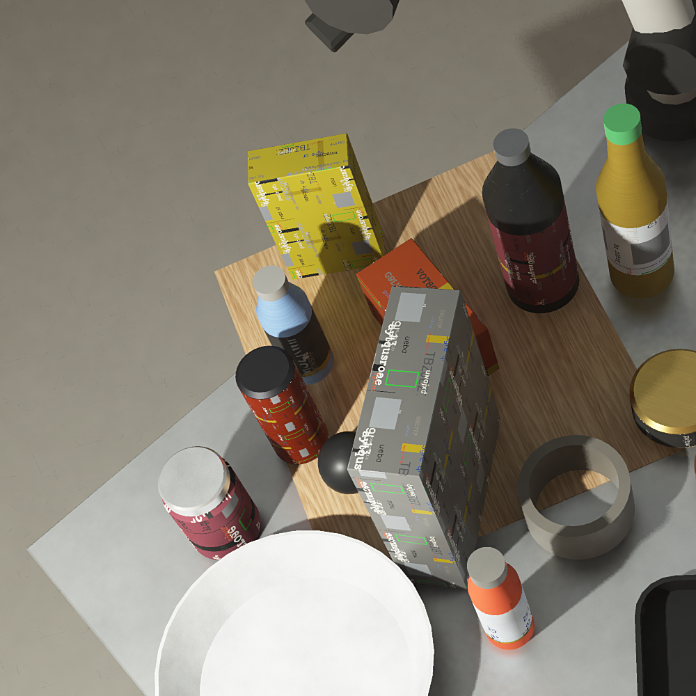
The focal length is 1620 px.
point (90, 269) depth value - 272 cm
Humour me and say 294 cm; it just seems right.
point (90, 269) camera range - 272 cm
